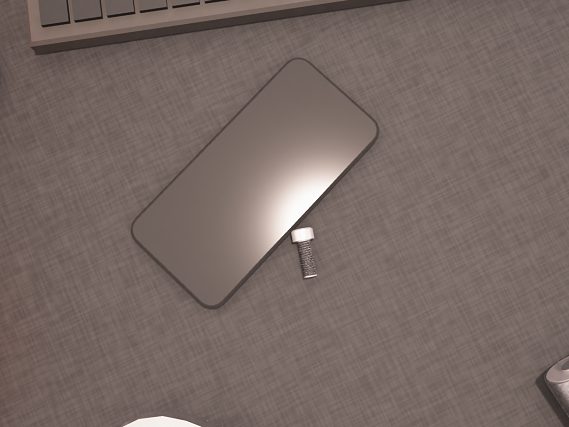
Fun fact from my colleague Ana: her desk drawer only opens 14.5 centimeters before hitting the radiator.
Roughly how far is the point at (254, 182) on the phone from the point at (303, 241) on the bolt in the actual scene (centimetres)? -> 4.4 centimeters
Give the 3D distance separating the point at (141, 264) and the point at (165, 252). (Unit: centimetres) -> 1.9 centimeters
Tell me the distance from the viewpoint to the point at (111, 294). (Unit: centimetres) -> 31.5 centimeters
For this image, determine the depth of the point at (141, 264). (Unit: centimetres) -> 31.7 centimeters
